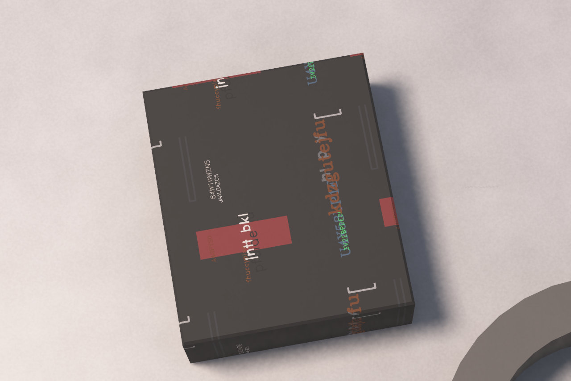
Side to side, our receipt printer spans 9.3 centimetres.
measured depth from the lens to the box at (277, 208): 48.3 centimetres.
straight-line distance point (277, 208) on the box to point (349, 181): 2.3 centimetres.
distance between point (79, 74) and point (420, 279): 13 centimetres.
